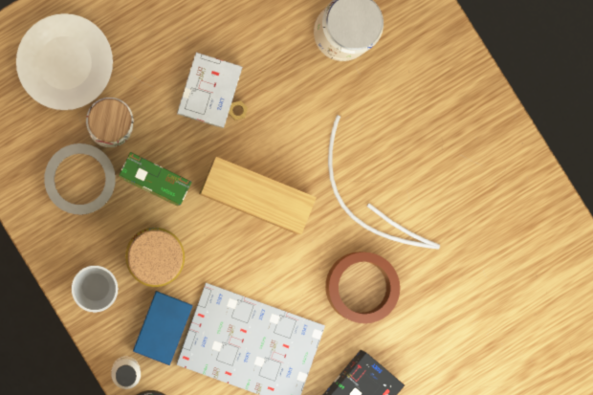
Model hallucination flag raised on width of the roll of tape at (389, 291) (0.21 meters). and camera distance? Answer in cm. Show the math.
Actual size ≈ 10.7 cm
Opposite edges: (325, 287), (399, 287)
Size in pixels = 399 − 325 = 74 px
Focal length ≈ 1870 px
Distance = focal length × actual size ÷ size in pixels = 1870 × 10.7 ÷ 74 = 270.4 cm
